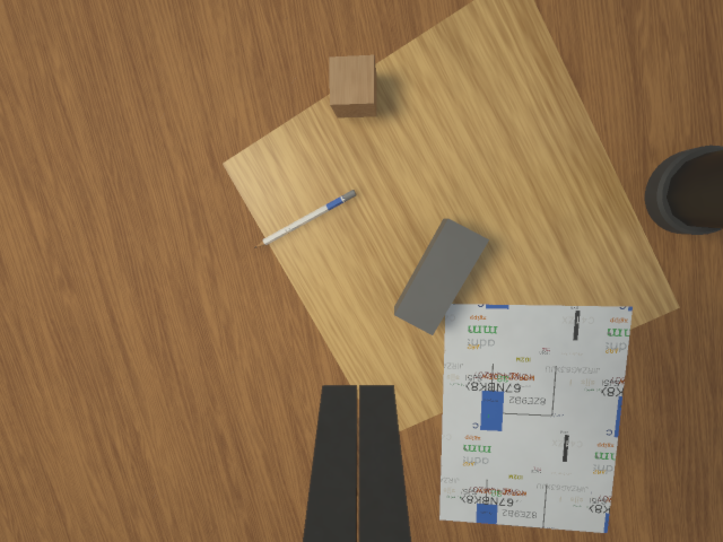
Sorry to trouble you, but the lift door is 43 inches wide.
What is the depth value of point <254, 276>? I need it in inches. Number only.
16.9
